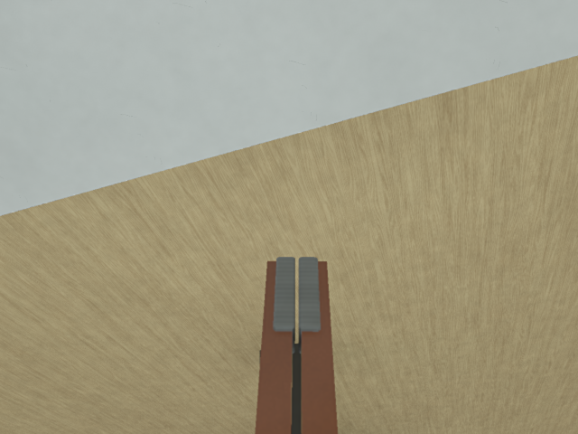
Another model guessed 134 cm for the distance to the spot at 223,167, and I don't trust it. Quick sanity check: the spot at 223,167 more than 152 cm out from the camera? Nope.
